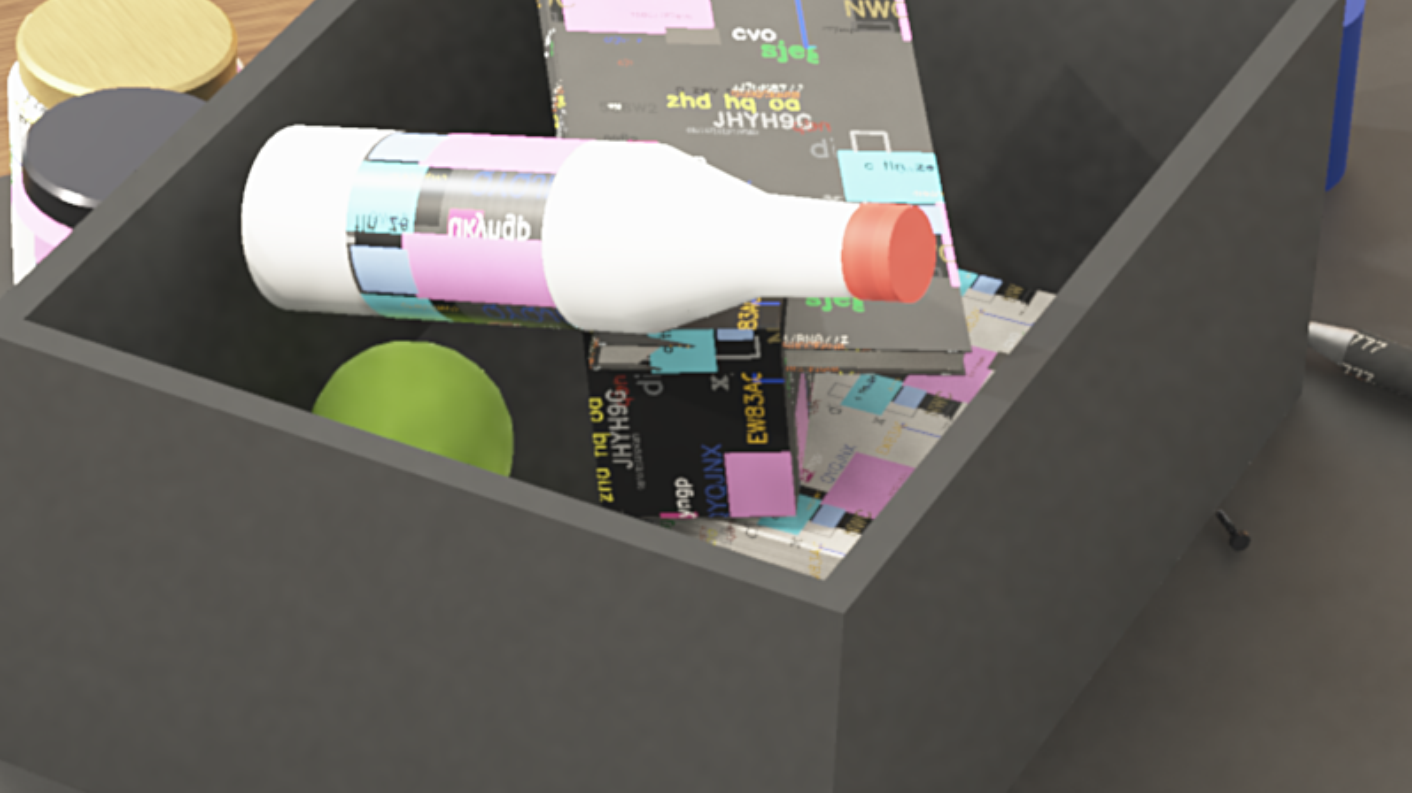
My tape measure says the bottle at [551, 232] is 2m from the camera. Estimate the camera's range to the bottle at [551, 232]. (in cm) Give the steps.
Depth = 200.0 cm (your figure)
Answer: 200.0 cm
